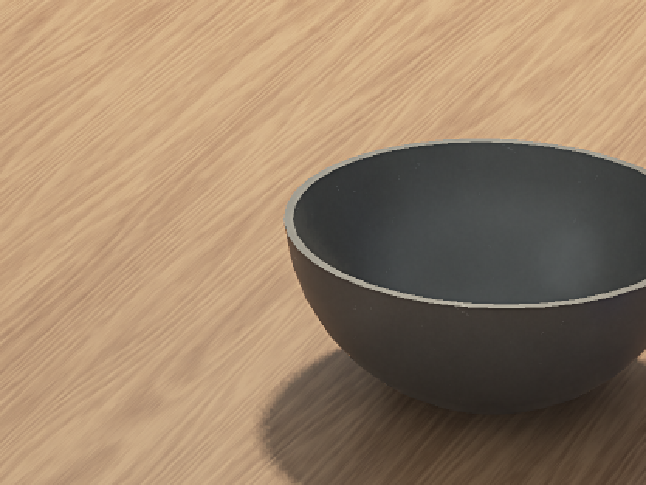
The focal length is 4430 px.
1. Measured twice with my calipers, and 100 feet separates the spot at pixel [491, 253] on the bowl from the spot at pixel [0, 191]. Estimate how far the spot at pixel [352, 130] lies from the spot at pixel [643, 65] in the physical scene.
0.4 feet.
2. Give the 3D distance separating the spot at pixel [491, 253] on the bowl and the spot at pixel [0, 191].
That 100 feet doesn't fit this picture. I'd estimate 0.7 feet.
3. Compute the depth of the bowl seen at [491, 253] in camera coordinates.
4.9 feet.
